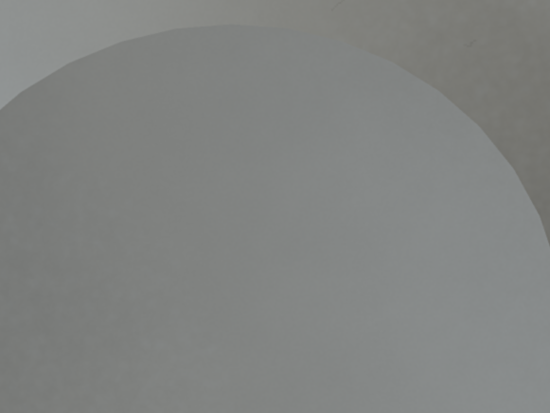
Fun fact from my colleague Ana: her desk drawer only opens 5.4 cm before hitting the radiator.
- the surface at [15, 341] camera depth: 45.8 cm
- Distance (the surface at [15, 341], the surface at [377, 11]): 11 cm
